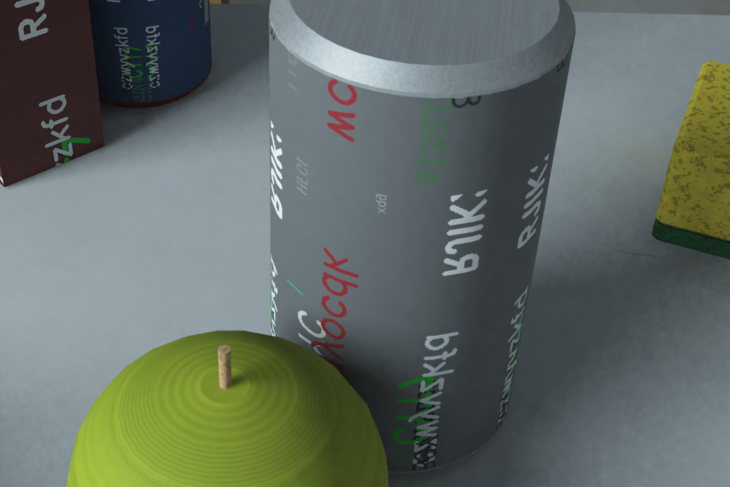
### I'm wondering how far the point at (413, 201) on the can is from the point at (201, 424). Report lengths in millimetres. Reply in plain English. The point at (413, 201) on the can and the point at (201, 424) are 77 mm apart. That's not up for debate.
I get 77 mm.

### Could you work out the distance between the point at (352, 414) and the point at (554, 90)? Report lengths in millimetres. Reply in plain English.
Straight line: 98 mm.

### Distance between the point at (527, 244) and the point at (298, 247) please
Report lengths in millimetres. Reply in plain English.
Straight line: 64 mm.

